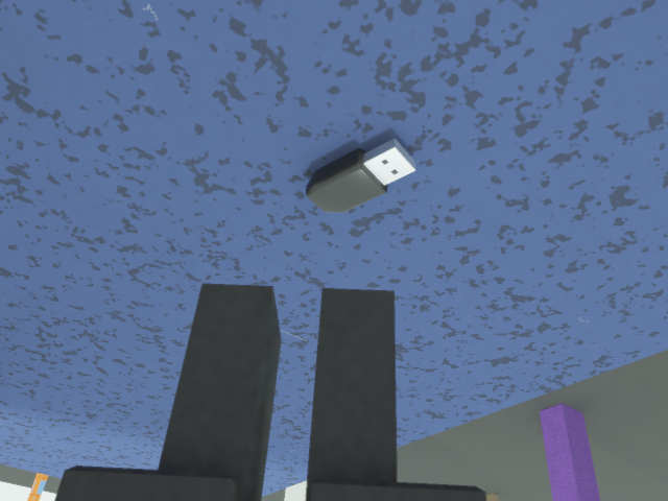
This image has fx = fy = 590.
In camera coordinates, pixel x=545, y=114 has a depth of 17.2 centimeters.
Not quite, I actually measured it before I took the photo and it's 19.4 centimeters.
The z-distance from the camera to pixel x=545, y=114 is 19.4 centimeters.
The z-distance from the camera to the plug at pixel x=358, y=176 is 20.9 centimeters.
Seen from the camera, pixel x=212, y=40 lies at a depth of 18.1 centimeters.
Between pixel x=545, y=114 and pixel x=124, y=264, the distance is 19.8 centimeters.
